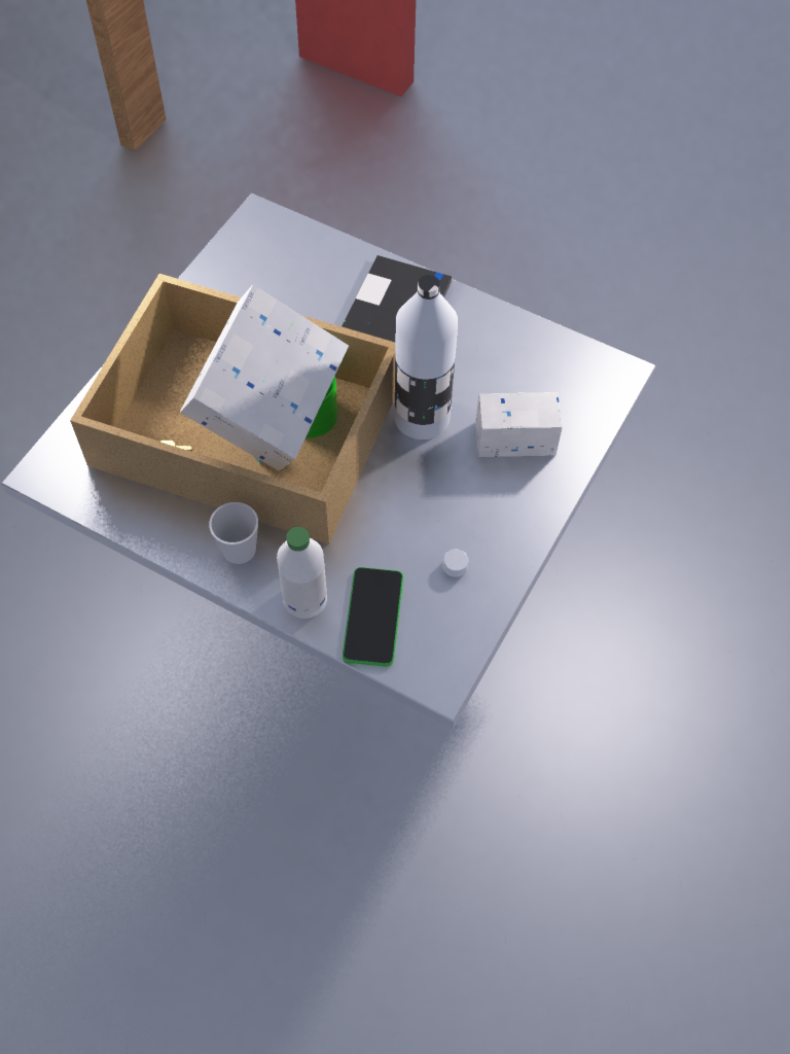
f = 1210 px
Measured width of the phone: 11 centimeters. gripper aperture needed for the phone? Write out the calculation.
Actual size: about 11.0 cm, as given
There's nothing to calculate: the width is 11.0 cm.
